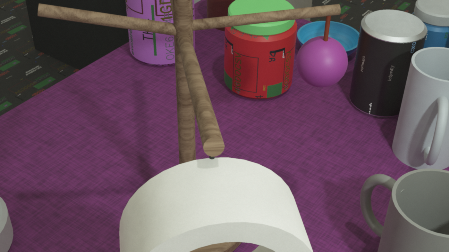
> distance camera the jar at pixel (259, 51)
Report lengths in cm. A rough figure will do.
74
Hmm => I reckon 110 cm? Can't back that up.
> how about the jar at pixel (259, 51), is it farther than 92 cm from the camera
nope
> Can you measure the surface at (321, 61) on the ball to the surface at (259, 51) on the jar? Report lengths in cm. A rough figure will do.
24
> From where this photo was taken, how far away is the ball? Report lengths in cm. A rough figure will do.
51
